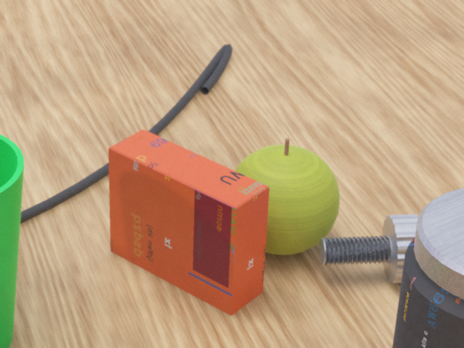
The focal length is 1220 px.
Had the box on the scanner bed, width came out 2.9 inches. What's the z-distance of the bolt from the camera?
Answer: about 20.5 inches
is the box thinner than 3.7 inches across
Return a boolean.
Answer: true
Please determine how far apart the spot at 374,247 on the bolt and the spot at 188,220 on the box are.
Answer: about 3.3 inches
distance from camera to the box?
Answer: about 19.7 inches
